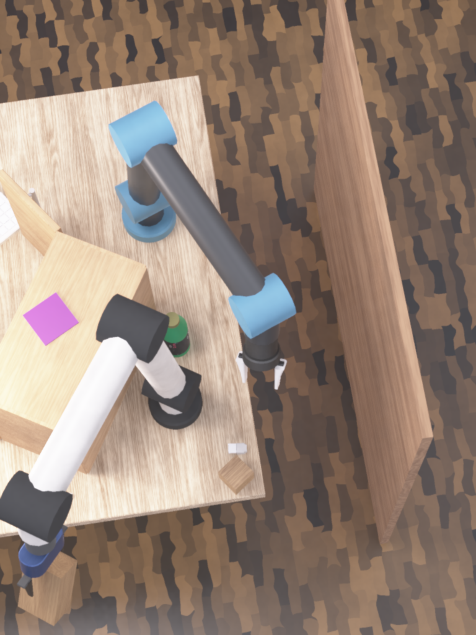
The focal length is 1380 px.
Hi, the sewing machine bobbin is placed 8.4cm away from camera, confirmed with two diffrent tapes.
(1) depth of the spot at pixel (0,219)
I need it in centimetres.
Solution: 295
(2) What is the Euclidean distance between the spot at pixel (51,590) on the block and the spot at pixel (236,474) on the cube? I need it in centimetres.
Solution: 52
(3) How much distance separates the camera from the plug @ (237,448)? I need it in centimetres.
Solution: 277
